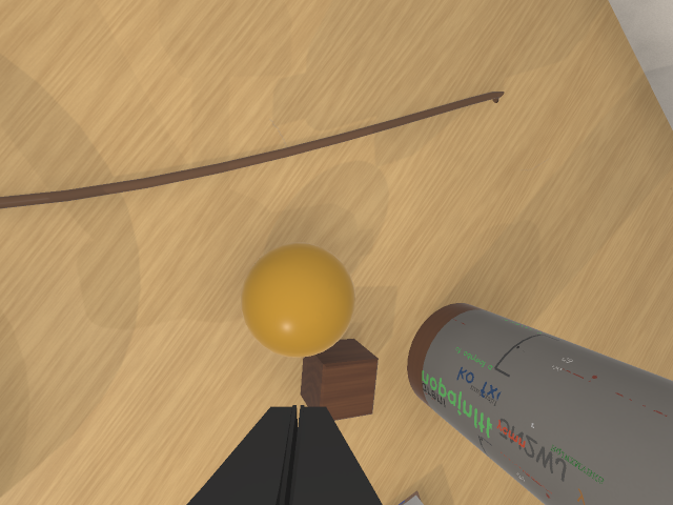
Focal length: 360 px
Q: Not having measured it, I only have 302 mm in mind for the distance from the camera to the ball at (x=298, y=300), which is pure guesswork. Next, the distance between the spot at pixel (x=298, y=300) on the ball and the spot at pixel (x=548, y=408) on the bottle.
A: 107 mm
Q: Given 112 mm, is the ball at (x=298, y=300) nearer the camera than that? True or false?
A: False
